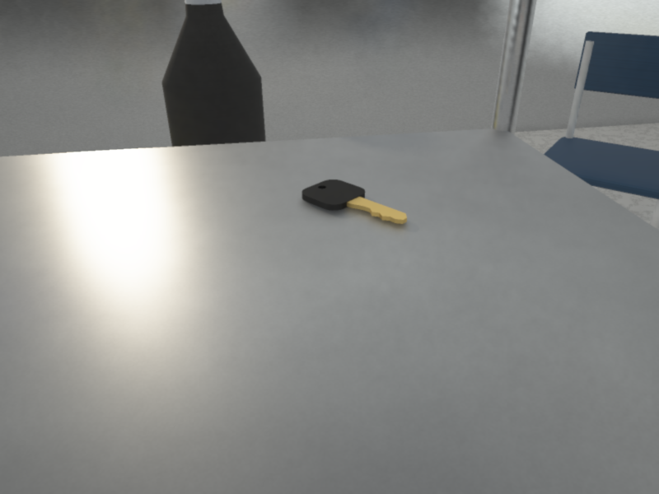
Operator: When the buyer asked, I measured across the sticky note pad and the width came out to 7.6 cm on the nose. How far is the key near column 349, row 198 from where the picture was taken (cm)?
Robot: 24.4
